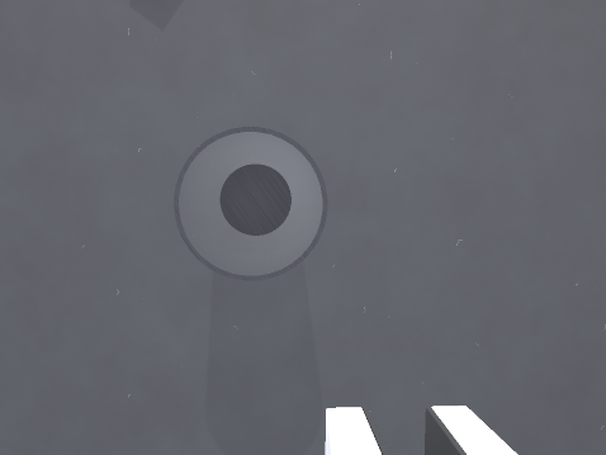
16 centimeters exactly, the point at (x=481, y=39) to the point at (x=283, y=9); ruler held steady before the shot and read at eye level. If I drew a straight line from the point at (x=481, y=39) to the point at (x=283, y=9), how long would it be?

16 centimeters

